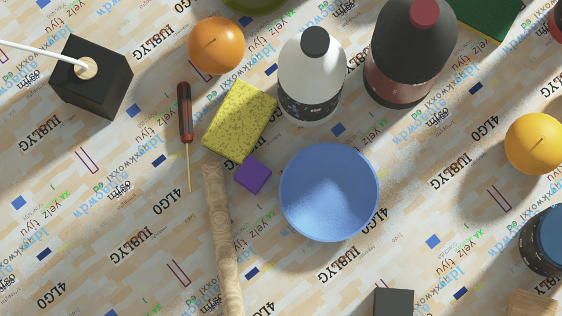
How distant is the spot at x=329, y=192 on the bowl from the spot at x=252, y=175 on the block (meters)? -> 0.1 m.
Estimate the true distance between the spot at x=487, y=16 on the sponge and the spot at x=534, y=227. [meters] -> 0.28 m.
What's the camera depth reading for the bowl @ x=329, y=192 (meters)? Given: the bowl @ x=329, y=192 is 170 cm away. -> 1.7 m.
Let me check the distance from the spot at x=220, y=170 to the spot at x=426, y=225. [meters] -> 0.26 m.
